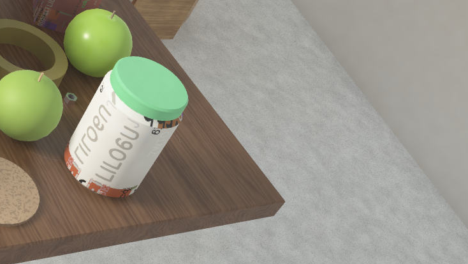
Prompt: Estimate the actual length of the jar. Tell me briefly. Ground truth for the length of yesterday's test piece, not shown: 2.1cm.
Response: Probably 14.3cm.

